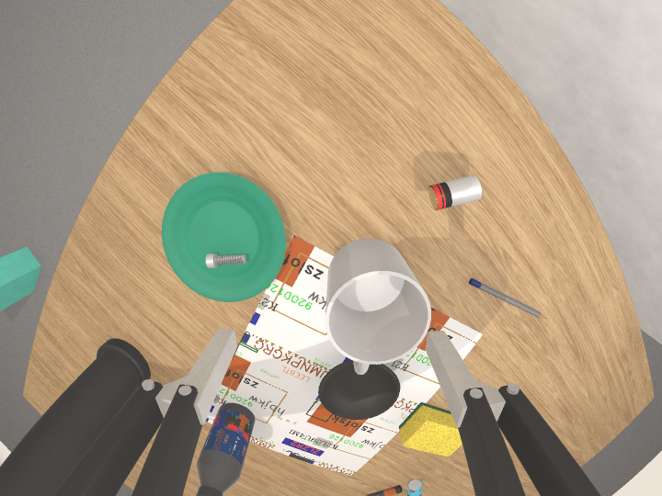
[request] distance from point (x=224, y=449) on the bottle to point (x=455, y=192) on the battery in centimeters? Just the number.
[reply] 39
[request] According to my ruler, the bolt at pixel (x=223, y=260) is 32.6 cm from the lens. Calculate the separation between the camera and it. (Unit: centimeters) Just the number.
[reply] 32.6
